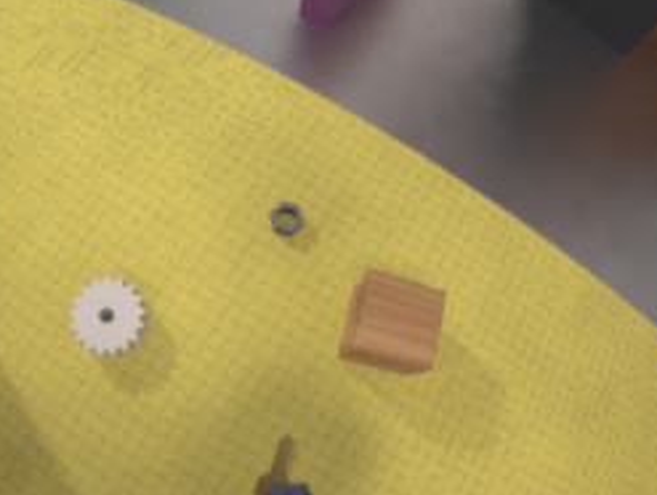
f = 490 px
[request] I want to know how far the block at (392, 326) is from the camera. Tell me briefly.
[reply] The block at (392, 326) sits about 8.5 inches away.
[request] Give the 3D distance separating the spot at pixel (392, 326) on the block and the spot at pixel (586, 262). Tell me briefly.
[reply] They're about 48.3 inches apart.
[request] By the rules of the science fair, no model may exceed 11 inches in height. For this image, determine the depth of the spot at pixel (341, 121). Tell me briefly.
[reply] The depth is 11.5 inches.
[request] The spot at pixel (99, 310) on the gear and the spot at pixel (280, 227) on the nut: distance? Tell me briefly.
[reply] I'd say 4 inches.
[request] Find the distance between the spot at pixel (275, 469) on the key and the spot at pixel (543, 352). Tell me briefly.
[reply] Straight line: 6.7 inches.
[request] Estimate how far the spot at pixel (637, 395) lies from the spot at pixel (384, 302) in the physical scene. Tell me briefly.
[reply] The distance is about 8 inches.
